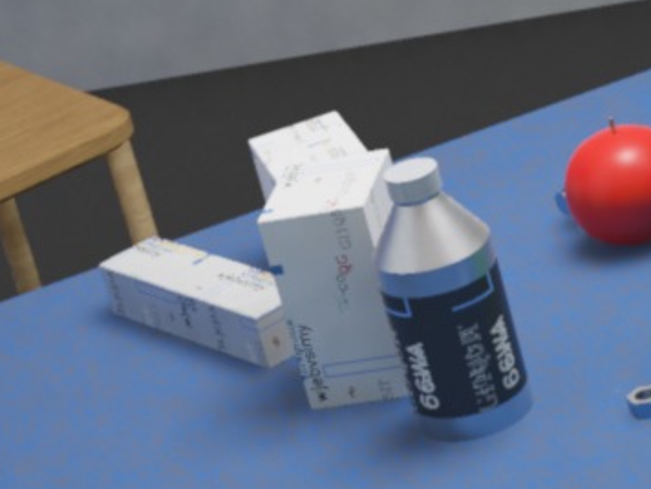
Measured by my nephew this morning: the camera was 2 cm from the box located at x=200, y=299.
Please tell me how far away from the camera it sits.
That 2 cm doesn't fit this picture. I'd estimate 2.03 metres.
